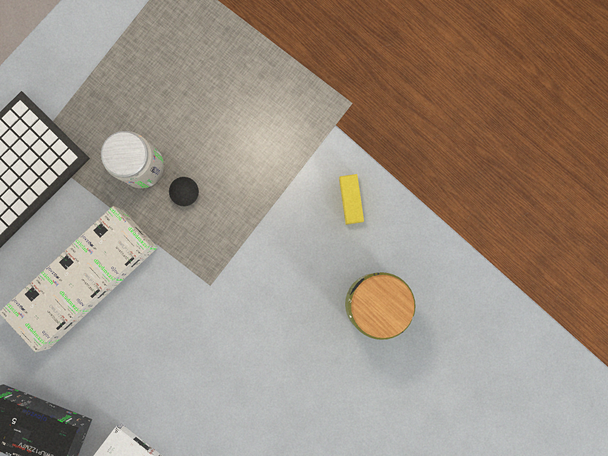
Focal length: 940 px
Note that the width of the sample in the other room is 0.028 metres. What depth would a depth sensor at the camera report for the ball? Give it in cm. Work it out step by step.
Real span ≈ 3.8 cm
Edge pixels: (169, 191), (198, 191)
Span in the image = 198 - 169 = 29 px
Distance = focal length * real span / span in the image = 940 * 3.8 / 29 = 123.2 cm
